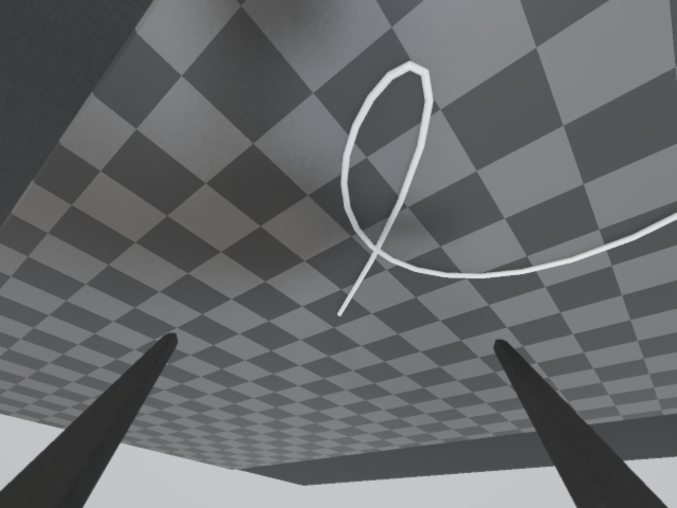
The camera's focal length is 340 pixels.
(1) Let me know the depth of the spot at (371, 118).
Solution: approx. 17.9 cm
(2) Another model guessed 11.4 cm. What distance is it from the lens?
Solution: approx. 17.9 cm
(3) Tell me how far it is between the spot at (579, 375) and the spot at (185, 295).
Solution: approx. 43.6 cm
